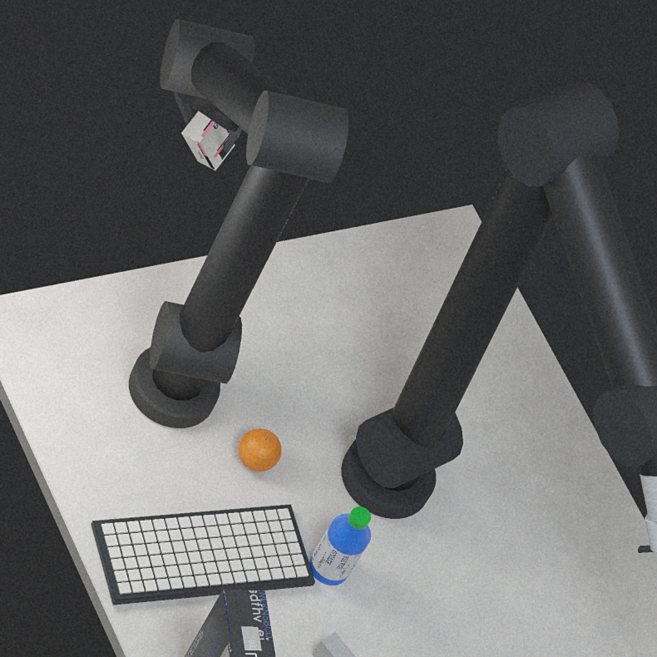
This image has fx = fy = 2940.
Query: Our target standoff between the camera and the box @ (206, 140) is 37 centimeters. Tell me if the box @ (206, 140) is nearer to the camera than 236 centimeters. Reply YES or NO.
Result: NO
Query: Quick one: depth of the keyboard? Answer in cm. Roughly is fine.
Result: 411 centimeters
